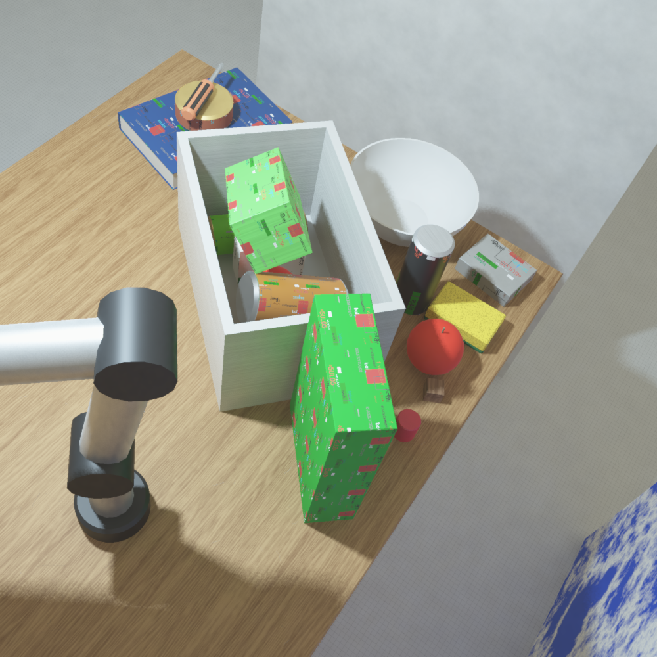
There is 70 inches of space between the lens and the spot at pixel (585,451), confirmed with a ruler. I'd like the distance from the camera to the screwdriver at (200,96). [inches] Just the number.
45.3
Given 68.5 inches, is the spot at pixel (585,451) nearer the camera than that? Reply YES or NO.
NO
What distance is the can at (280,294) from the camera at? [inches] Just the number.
36.1
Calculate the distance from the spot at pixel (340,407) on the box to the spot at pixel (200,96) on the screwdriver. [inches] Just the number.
24.8
